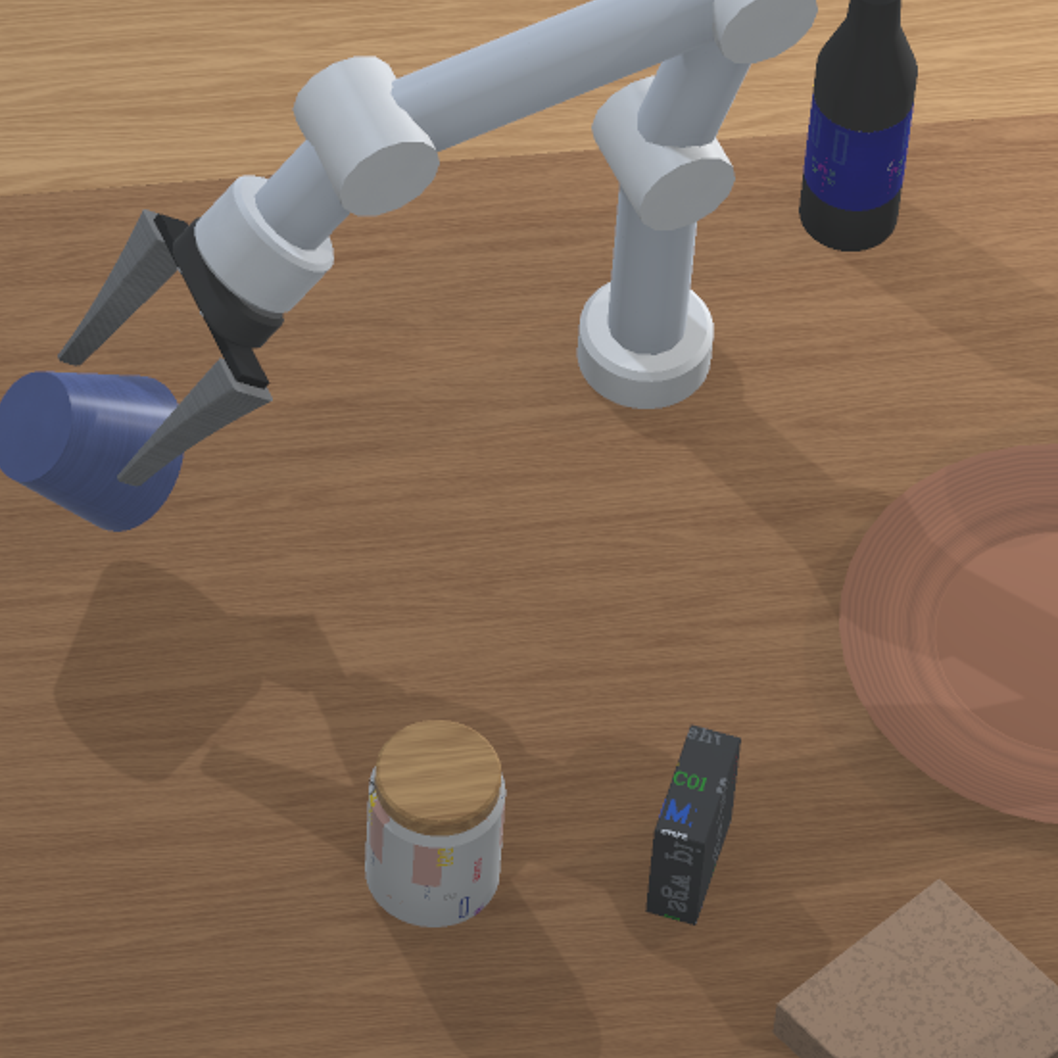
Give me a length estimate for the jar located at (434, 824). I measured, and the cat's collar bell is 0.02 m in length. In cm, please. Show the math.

Depth ~ 399.5 cm
Opposite edges: (430, 926), (440, 721)
Span in pixels = sqrt((440 - 430)**2 + (926 - 721)**2) = 205 px
Focal length ~ 7190 px
Actual span = depth * span in pixels / focal length = 399.5 * 205 / 7190 = 11.4 cm
